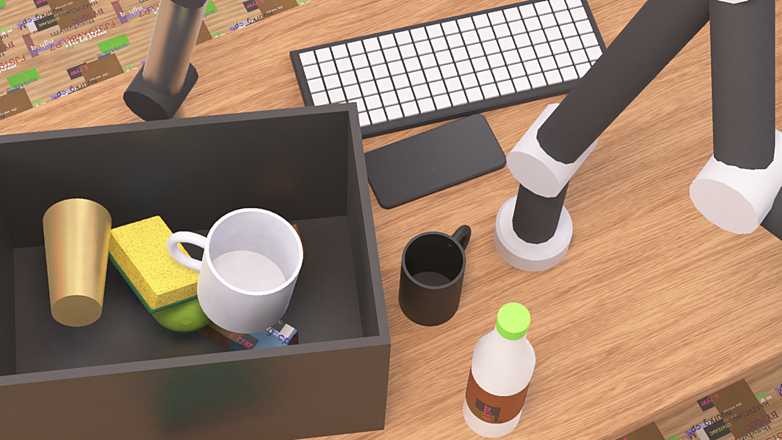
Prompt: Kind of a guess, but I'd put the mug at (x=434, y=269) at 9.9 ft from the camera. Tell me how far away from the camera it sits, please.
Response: The mug at (x=434, y=269) sits about 5.6 ft away.

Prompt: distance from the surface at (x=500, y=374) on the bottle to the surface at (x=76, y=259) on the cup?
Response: Around 1.3 ft.

